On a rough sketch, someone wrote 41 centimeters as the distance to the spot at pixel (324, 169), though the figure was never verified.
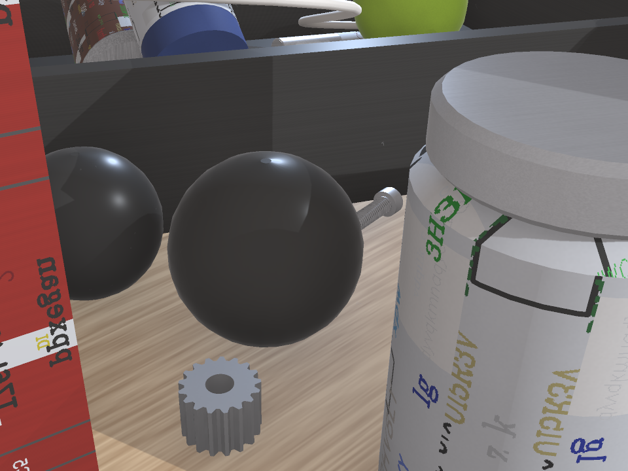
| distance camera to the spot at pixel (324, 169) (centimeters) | 34 |
